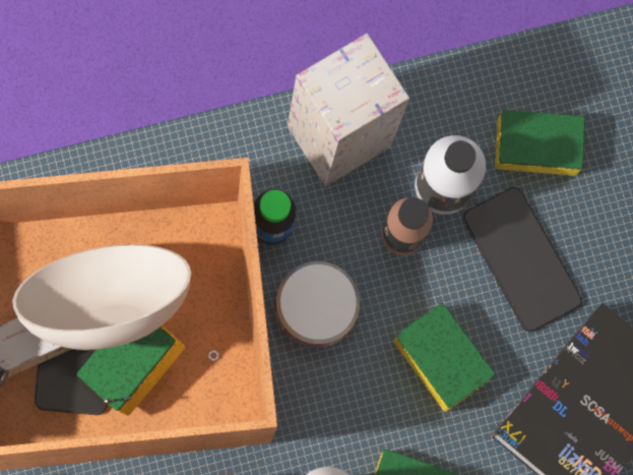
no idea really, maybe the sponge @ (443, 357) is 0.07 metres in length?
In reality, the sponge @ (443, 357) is 0.06 metres wide.
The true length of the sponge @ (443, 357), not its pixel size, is 0.09 metres.
